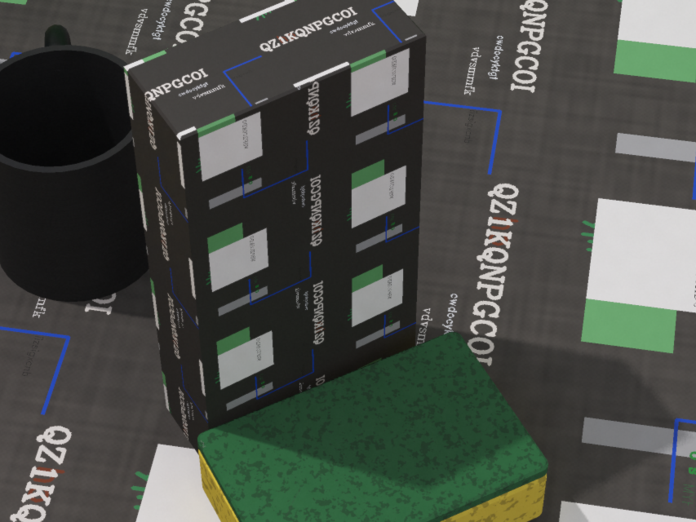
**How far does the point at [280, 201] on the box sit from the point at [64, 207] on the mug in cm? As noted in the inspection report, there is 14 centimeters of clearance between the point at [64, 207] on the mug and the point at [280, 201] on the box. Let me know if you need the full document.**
14 centimeters

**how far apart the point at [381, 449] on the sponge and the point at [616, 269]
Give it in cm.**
15.7 centimeters

